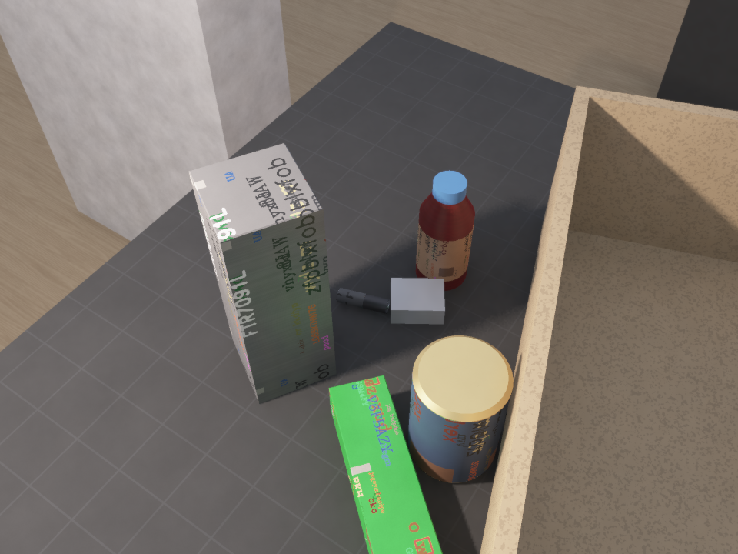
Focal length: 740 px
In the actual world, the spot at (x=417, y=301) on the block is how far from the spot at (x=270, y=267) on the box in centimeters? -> around 20.7 cm
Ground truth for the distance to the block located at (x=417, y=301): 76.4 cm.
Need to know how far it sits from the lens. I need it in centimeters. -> 76.4 cm
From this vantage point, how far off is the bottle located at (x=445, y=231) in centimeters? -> around 73 cm
